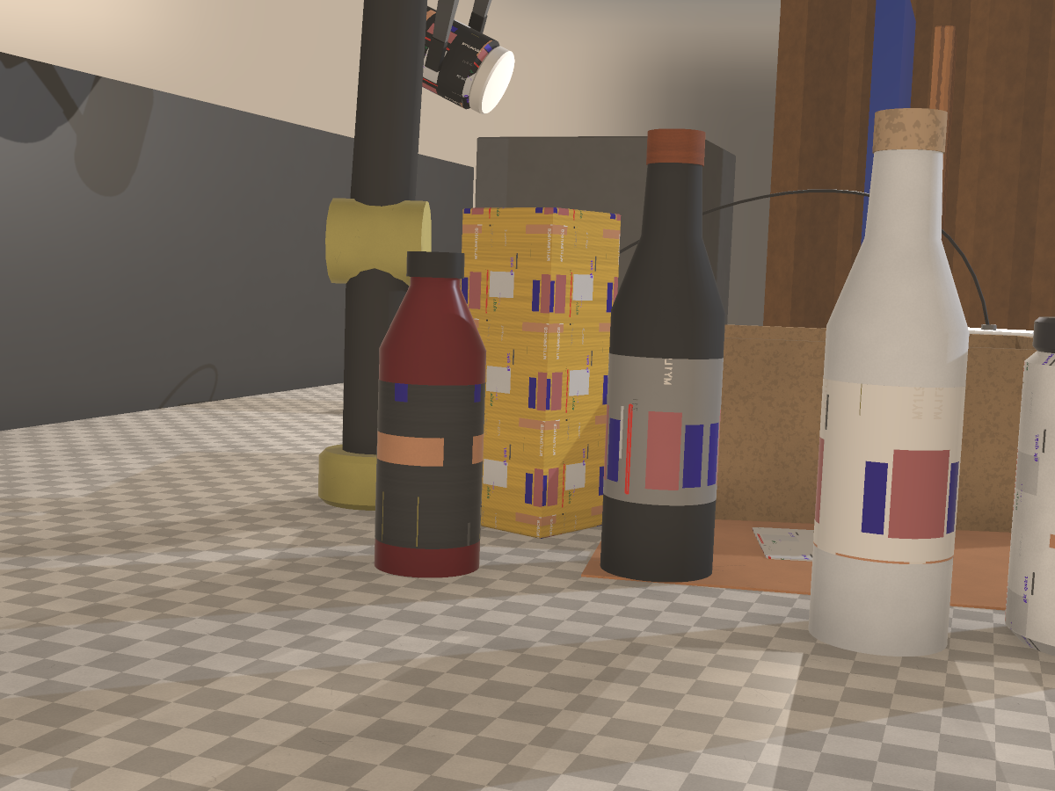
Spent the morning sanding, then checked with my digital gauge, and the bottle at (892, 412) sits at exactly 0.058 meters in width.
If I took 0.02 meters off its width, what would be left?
It works out to 0.038 meters.
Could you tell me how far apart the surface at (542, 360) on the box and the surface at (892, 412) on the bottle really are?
Straight-line distance, the surface at (542, 360) on the box to the surface at (892, 412) on the bottle: 0.253 meters.
